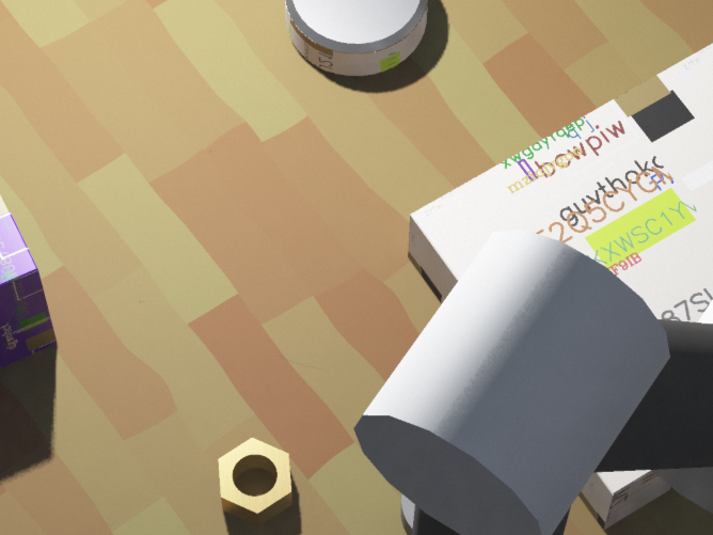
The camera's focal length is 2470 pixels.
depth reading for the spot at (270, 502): 134 centimeters.
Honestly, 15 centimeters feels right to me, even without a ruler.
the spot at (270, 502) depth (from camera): 134 centimeters.
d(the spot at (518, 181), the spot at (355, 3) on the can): 16 centimeters.
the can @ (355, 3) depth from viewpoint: 146 centimeters.
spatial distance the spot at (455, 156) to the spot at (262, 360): 17 centimeters.
